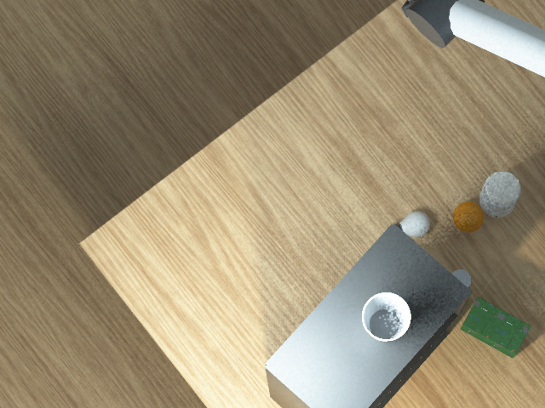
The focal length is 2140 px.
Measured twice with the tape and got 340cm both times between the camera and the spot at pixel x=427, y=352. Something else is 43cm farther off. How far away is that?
383cm
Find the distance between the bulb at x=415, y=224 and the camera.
341cm
